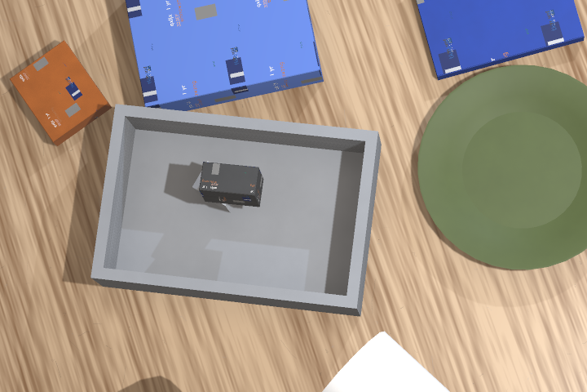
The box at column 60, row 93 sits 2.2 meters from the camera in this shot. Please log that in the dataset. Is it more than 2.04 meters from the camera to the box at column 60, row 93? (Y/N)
Y

